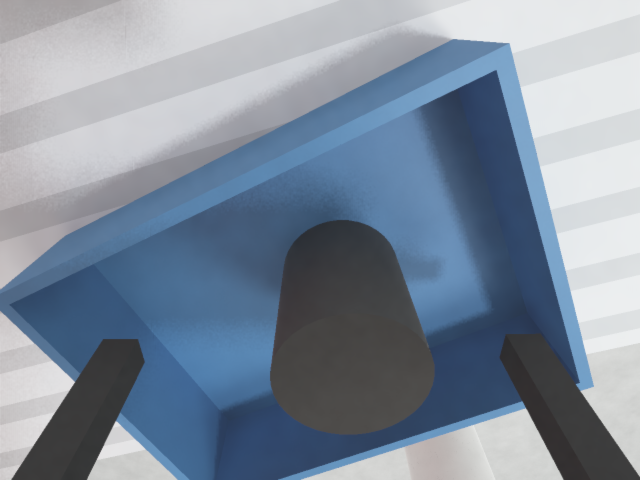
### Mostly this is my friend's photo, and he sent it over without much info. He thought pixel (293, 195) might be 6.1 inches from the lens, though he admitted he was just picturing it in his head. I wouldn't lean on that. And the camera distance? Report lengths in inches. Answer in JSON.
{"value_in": 5.6}

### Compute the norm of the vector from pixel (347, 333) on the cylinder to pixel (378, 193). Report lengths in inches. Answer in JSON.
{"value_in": 2.3}

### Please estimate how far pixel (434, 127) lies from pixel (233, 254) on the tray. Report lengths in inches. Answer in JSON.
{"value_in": 3.3}

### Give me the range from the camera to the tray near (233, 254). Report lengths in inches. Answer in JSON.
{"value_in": 6.1}

